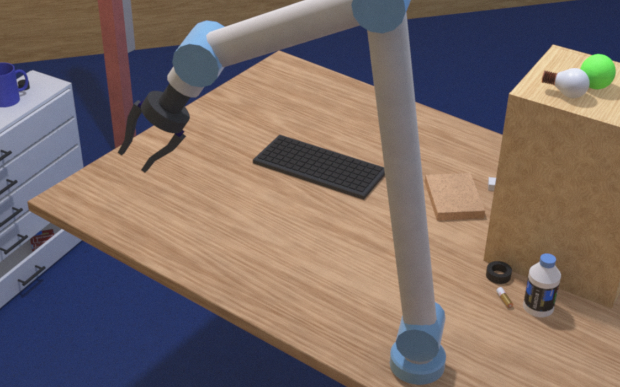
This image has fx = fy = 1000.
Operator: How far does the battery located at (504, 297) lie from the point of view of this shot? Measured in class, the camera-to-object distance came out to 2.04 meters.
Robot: The camera is 2.04 meters from the battery located at (504, 297).
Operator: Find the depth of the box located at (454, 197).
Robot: The depth is 2.3 meters.
